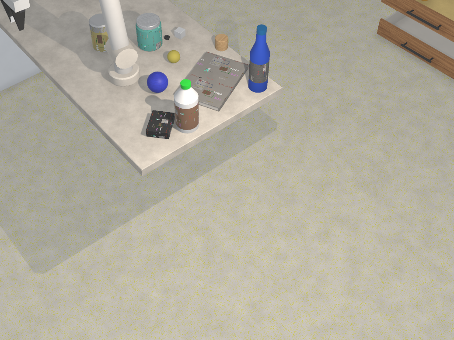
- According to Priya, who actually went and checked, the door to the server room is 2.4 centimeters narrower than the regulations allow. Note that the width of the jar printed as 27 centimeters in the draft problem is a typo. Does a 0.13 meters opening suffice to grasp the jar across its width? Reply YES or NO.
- YES
